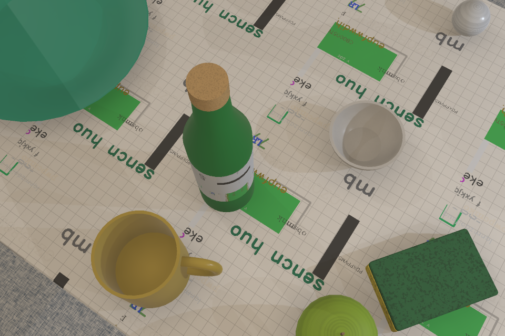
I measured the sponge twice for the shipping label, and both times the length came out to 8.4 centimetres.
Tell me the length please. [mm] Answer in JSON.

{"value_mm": 84}

